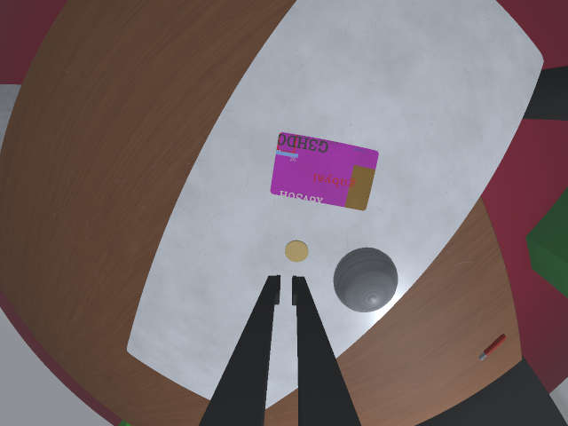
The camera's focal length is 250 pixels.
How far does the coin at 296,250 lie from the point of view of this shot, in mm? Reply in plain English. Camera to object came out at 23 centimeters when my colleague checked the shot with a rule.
The stated value is 230 millimeters.
